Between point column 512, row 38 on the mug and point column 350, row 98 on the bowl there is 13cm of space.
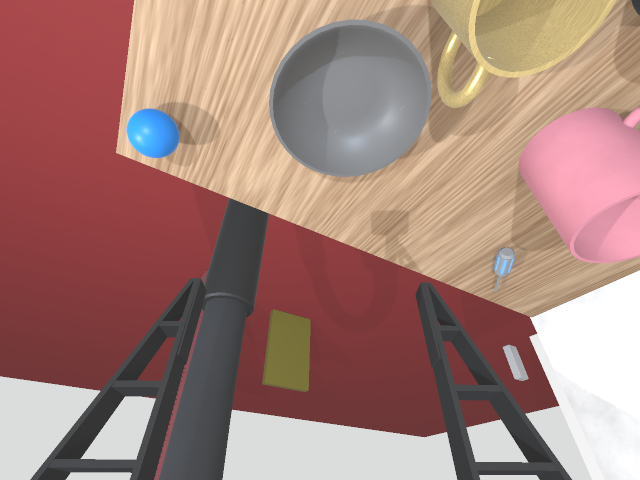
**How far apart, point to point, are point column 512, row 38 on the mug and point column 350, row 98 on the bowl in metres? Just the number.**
0.13

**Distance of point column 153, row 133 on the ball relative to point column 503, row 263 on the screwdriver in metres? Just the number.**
0.457

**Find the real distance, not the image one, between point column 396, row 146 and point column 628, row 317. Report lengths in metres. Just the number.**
0.507

